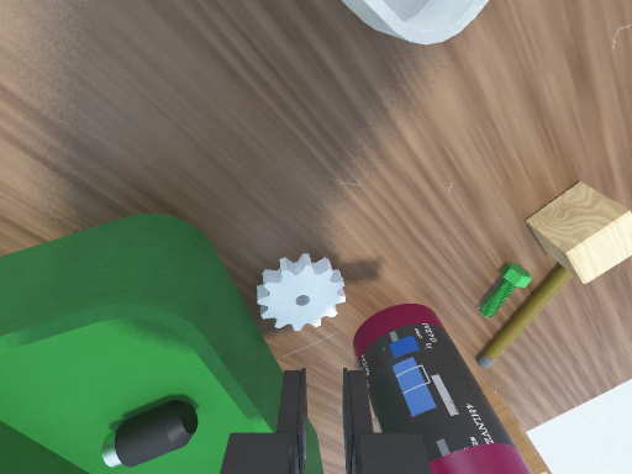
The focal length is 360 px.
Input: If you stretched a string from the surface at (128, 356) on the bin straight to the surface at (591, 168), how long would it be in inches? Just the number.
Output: 9.7
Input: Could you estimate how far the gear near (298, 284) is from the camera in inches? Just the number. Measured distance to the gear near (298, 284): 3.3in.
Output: 3.3
